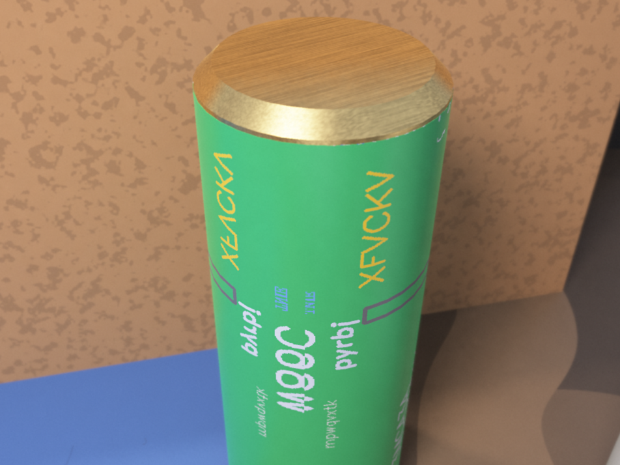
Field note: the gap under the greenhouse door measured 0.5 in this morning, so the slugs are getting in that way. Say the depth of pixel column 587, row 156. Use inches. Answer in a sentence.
That's 9.8 in.
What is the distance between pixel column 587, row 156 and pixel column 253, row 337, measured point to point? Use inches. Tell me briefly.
About 5.9 in.
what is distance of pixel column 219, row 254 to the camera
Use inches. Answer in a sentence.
Its depth is about 6.1 in.
